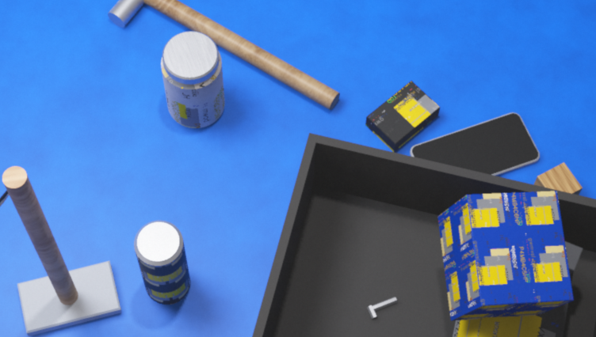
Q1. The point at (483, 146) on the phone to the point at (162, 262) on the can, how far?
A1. 45 cm

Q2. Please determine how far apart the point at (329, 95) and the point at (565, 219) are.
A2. 33 cm

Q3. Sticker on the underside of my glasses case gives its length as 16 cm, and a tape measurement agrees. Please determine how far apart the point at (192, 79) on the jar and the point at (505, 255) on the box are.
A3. 42 cm

